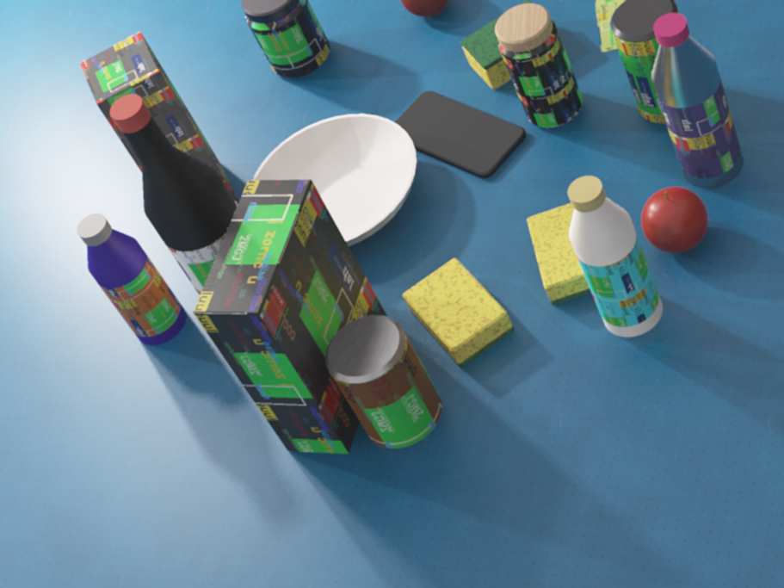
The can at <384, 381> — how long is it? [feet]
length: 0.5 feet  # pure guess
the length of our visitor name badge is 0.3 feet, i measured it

0.4 feet

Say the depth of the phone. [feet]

6.2 feet

